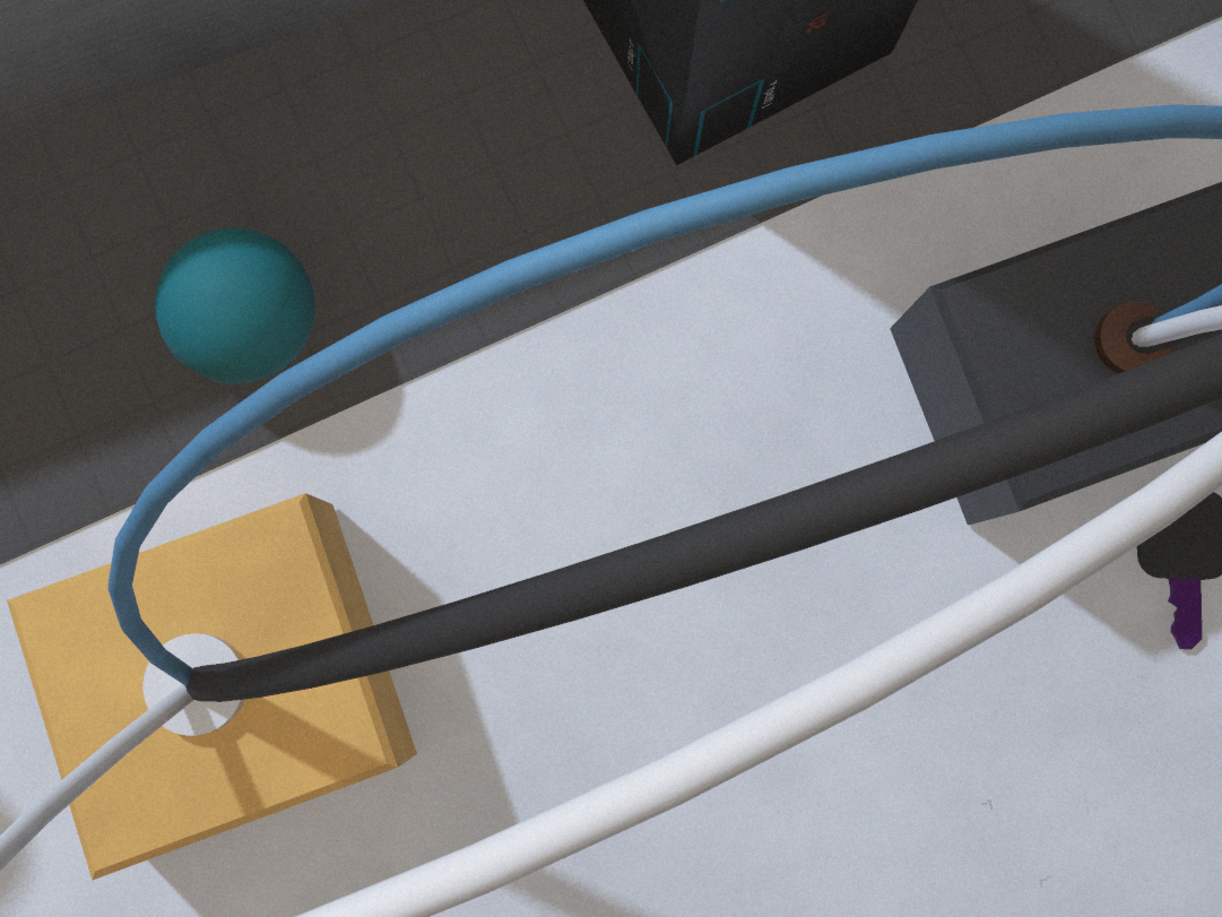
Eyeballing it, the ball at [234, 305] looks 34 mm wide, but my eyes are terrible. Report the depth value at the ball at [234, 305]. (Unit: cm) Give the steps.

Physical span: about 4.2 cm
Endpoints: (155, 306), (314, 306)
Span in pixels = 314 - 155 = 159 px
Focal length: about 1510 px
Distance from the camera = focal length * physical span / span in pixels = 1510 * 4.2 / 159 = 39.9 cm
